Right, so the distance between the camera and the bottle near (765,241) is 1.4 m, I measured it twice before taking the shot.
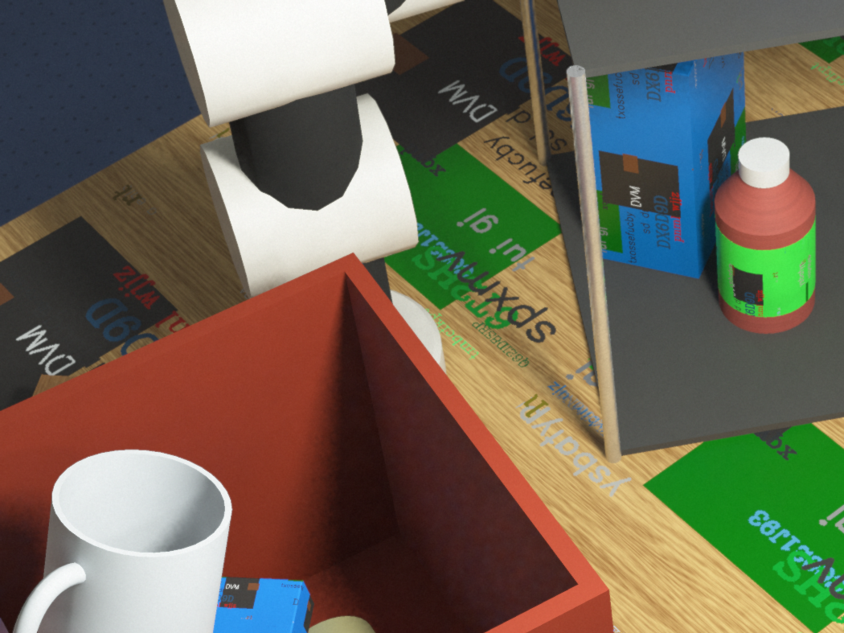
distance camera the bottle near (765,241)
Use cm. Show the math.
Distance = 140.0 cm (from the question)
There's nothing to calculate: the depth is 140.0 cm.
